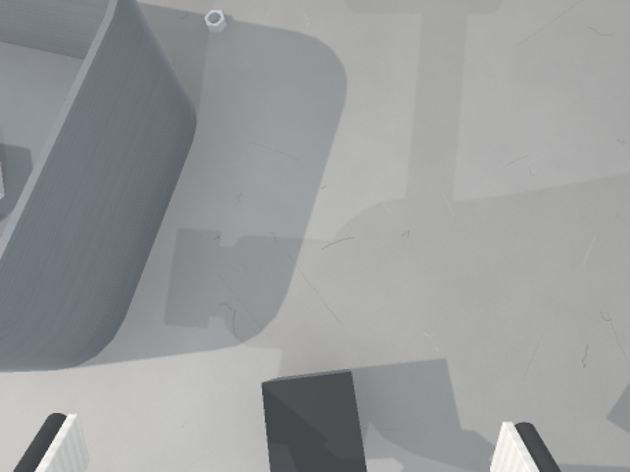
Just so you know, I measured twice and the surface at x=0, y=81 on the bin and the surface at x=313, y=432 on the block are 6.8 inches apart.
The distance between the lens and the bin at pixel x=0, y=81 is 6.6 inches.
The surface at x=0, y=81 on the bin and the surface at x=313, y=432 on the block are 6.8 inches apart.
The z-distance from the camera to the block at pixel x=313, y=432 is 4.1 inches.
